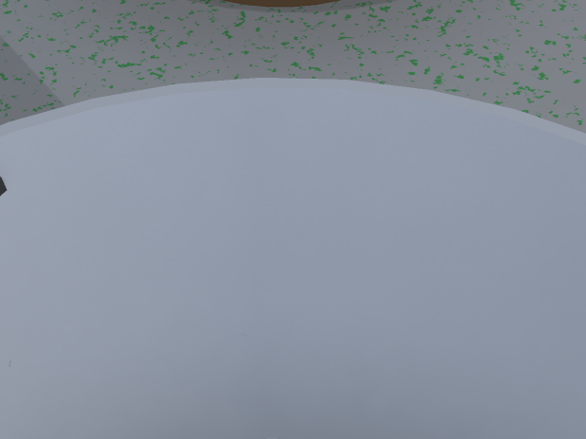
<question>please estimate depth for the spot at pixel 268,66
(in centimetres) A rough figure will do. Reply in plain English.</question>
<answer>About 39 centimetres.</answer>
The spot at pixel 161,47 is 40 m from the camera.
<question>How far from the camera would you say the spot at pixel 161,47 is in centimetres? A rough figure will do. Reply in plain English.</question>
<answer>It looks closer to 40 centimetres, so I'd double-check that 40 m.</answer>
